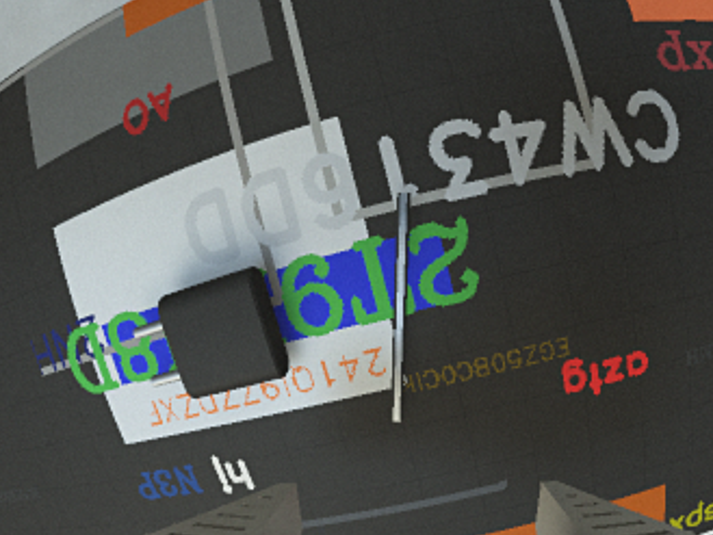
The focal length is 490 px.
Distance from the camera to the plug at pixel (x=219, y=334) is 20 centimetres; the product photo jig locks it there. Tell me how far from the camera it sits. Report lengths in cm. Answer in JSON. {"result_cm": 20}
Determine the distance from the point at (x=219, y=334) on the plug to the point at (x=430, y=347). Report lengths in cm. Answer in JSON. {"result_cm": 9.1}
